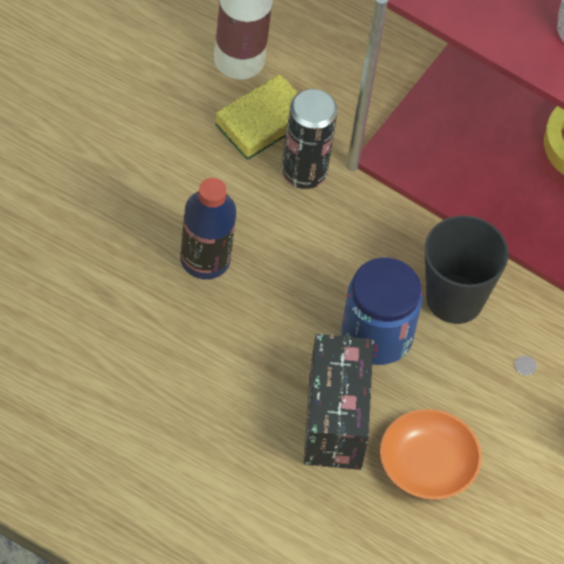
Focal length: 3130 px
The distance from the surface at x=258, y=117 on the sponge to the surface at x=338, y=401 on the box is 0.41 metres.
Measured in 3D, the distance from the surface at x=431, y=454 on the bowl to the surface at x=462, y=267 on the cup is 0.23 metres.
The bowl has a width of 0.11 metres.
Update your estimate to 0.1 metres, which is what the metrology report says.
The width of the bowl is 0.1 metres.
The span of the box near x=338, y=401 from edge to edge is 0.06 metres.
